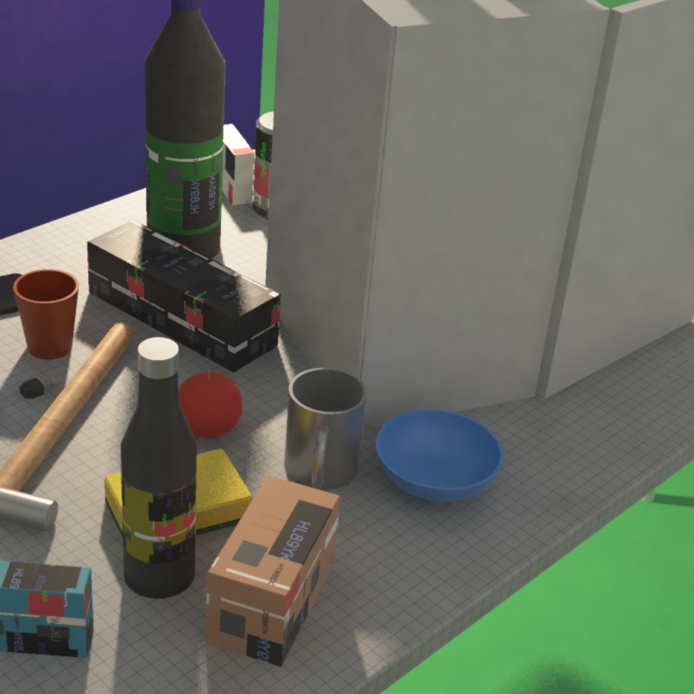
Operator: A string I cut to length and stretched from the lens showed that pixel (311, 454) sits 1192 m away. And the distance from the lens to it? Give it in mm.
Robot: Roughly 1192 mm. The 1192 m figure must have the wrong number or unit.
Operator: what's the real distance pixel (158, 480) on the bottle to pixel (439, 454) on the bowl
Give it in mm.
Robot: 344 mm
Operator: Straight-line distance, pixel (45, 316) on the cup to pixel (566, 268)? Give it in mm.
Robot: 519 mm
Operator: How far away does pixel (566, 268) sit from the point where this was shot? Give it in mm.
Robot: 1272 mm
